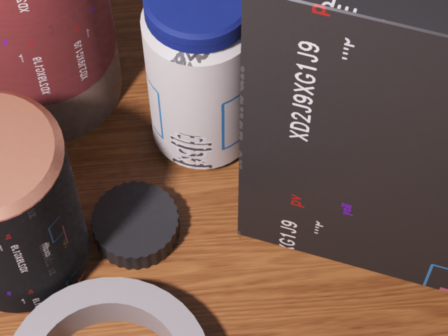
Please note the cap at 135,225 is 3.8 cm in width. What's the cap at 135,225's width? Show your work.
Physical span = 3.8 cm (your figure)
No estimate is needed, so the answer is 3.8 cm.
